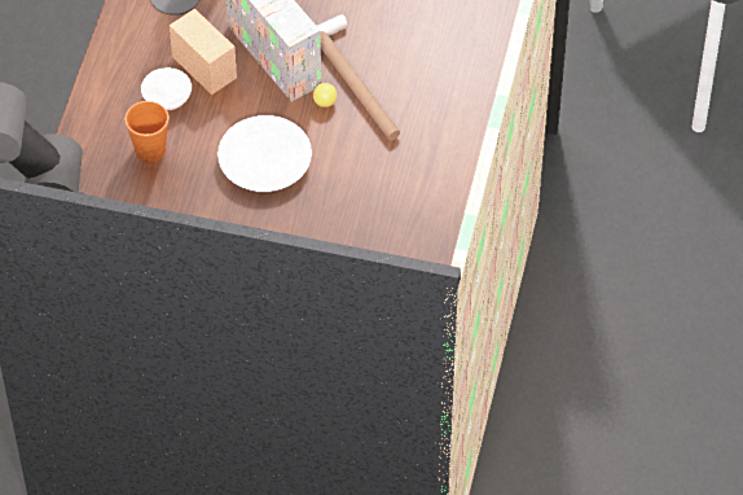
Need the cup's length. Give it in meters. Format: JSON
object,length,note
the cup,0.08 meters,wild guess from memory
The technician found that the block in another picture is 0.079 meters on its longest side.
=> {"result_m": 0.11}
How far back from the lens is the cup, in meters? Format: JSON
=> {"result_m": 4.98}
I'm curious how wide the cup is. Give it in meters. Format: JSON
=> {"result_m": 0.07}
